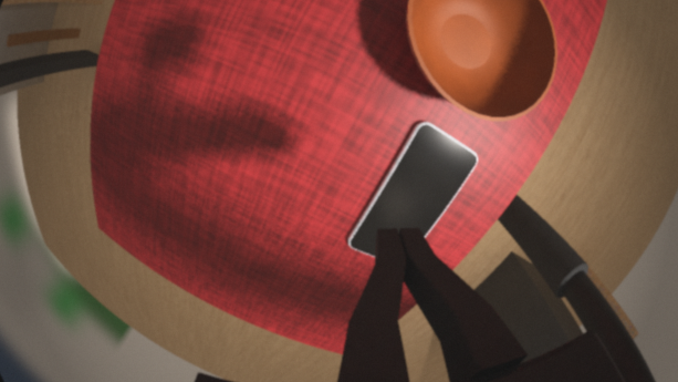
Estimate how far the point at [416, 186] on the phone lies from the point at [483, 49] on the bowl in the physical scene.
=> 0.155m.
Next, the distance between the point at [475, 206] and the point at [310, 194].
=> 0.187m.
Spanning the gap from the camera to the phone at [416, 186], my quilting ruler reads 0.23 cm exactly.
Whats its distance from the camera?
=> That 0.23 cm doesn't fit this picture. I'd estimate 0.233m.
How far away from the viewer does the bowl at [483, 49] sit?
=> 0.172m.
